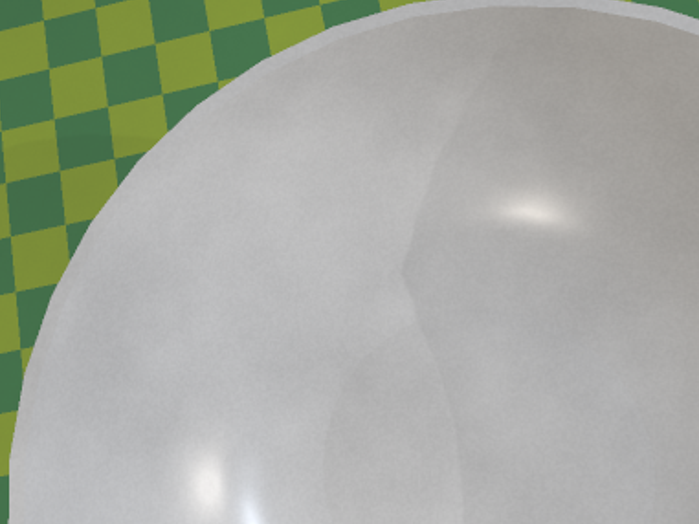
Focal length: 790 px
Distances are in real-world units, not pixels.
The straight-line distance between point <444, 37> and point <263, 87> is 4 centimetres.
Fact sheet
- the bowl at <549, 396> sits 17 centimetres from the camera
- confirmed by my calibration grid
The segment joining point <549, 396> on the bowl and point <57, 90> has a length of 14 centimetres.
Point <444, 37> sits 15 centimetres from the camera.
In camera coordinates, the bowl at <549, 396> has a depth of 17 centimetres.
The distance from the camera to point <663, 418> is 17 centimetres.
